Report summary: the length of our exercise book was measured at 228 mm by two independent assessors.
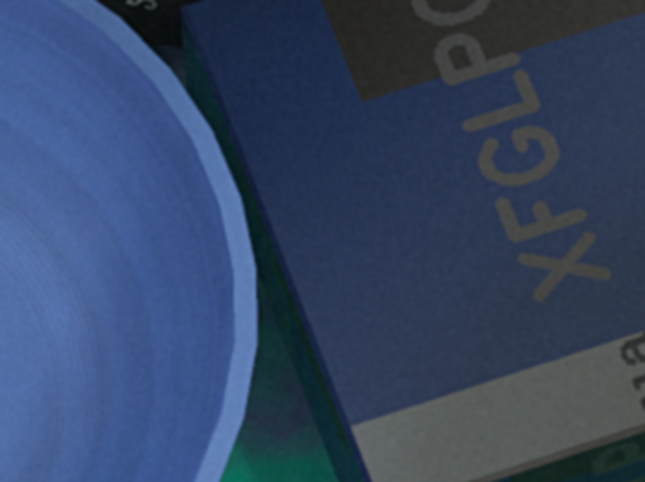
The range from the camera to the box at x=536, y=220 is 727 mm.
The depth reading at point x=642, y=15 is 741 mm.
